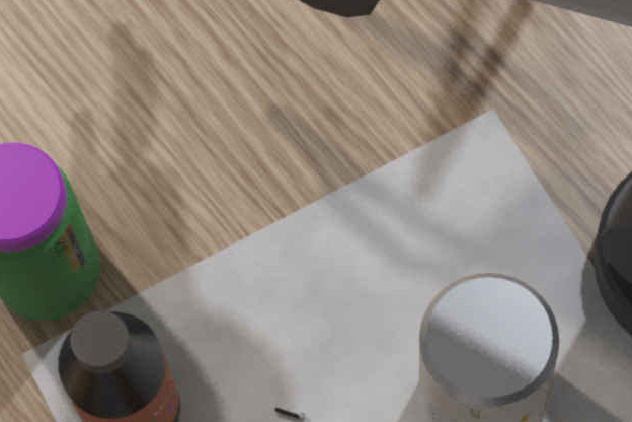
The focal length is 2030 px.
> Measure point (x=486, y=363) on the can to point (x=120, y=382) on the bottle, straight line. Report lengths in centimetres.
roughly 19.3 cm
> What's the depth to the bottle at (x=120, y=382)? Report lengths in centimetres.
roughly 107.3 cm
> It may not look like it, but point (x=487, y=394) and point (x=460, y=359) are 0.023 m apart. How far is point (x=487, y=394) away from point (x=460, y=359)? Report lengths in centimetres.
2.3 cm
